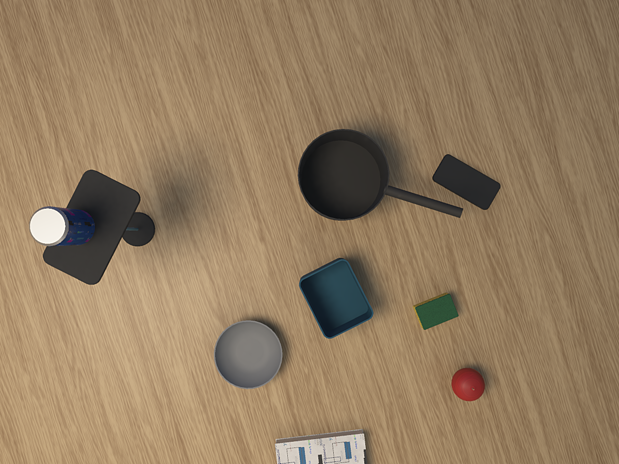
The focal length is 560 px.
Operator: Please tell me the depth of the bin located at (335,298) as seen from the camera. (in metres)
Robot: Roughly 1.33m.
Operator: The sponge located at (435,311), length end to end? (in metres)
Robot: Looks like 0.09m.
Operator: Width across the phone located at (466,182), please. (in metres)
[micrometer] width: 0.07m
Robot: 0.07m wide.
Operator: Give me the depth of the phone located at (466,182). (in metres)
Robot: Depth: 1.29m.
